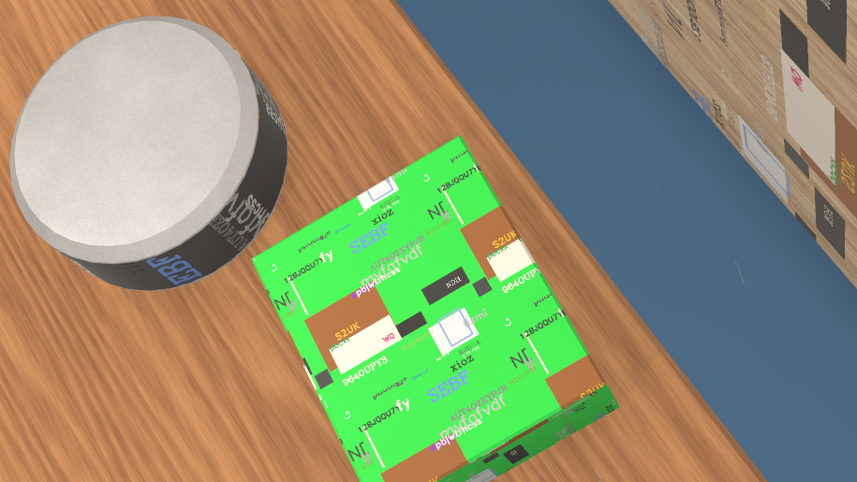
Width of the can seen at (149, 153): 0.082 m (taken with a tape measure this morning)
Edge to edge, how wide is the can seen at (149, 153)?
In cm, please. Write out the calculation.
Real span = 8.2 cm (given)
There's nothing to calculate: the width is 8.2 cm.
